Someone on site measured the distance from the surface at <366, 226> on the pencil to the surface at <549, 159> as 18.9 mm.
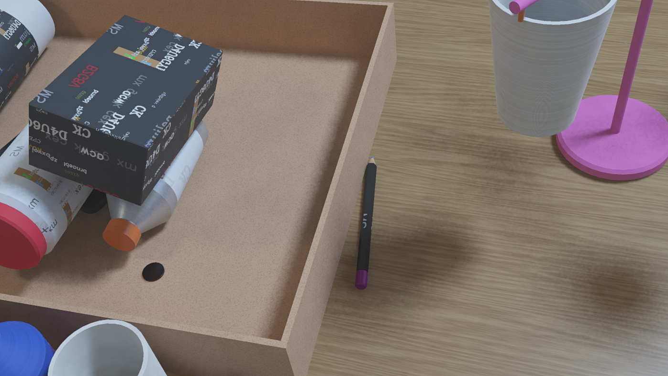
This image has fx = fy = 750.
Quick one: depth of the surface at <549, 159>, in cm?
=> The depth is 71.1 centimeters.
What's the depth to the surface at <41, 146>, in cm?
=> 59.4 centimeters or so.
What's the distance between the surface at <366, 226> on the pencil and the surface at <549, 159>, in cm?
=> That 18.9 mm doesn't fit this picture. I'd estimate 18.9 centimeters.
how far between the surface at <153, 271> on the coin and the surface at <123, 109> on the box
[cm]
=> The distance is about 15.5 centimeters.
